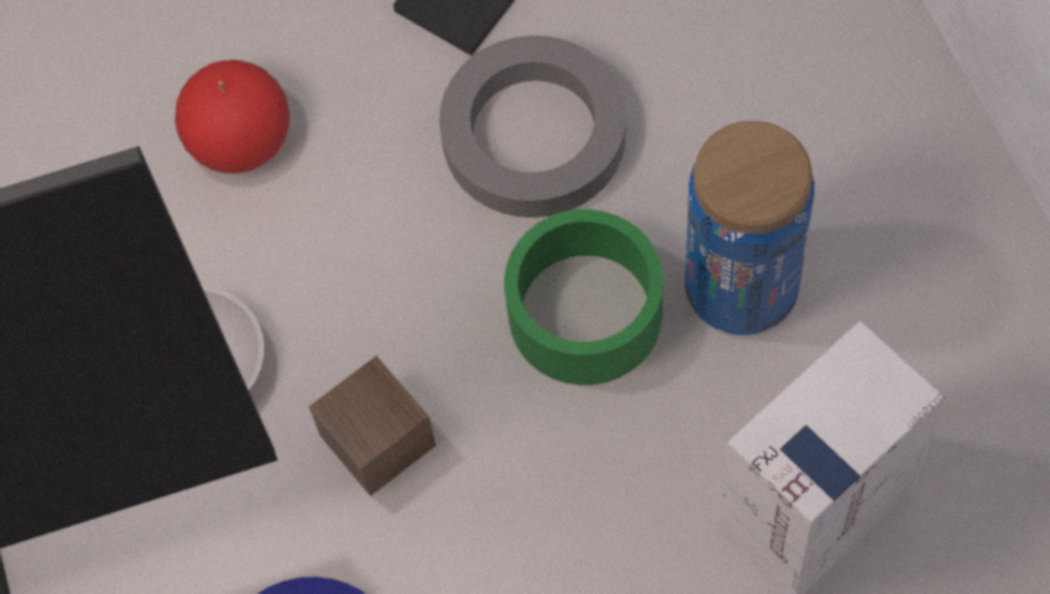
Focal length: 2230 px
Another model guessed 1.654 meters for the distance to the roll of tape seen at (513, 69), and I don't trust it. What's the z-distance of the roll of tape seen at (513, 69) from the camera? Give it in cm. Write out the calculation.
Real size ≈ 11.3 cm
Edges: (440, 126), (625, 126)
Size in pixels = 625 - 440 = 185 px
Distance from the camera = focal length * real size / size in pixels = 2230 * 11.3 / 185 = 136.2 cm
